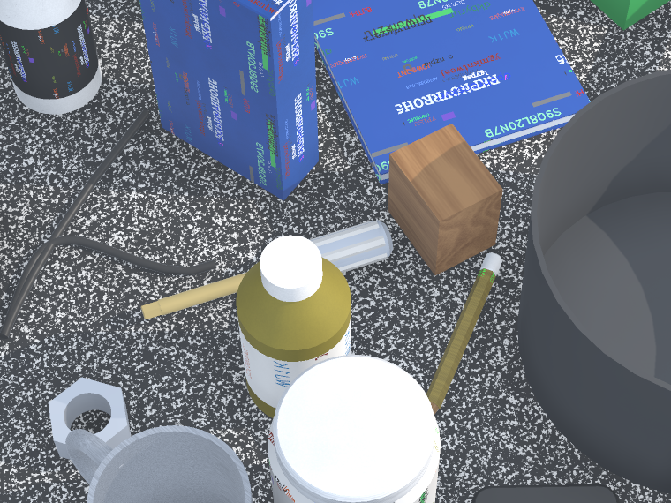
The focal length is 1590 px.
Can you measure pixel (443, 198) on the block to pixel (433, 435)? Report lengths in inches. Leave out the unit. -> 7.2
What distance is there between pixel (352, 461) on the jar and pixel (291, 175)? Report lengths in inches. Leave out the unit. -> 10
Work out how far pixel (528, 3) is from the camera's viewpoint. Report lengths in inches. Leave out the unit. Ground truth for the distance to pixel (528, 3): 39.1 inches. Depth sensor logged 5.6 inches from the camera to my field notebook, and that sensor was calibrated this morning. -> 39.1
